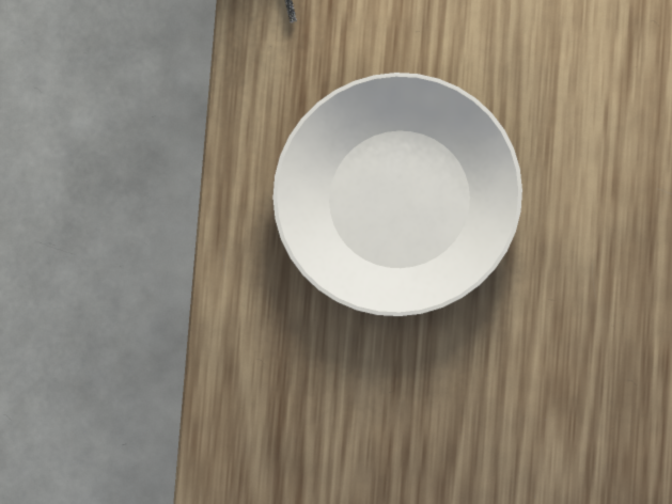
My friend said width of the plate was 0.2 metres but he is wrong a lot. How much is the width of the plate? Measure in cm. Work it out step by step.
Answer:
Depth ≈ 336.8 cm
Edge pixels: (286, 249), (508, 139)
Size in pixels = sqrt((508 - 286)^2 + (249 - 139)^2) = 248 px
Focal length ≈ 4470 px
Real size = depth * size in pixels / focal length = 336.8 * 248 / 4470 = 18.7 cm
